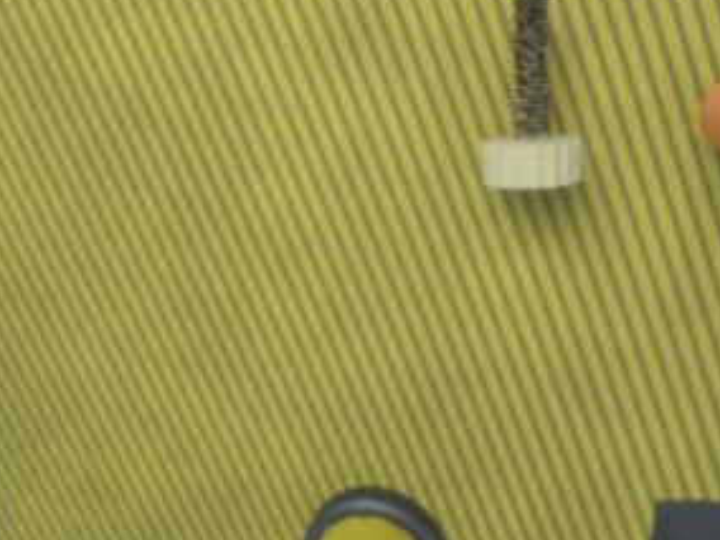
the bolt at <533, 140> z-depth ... 366 millimeters.
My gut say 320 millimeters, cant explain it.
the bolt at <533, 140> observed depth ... 366 millimeters.
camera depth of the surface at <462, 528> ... 468 millimeters.
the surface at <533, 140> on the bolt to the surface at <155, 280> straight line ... 241 millimeters.
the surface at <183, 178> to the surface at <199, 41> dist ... 77 millimeters.
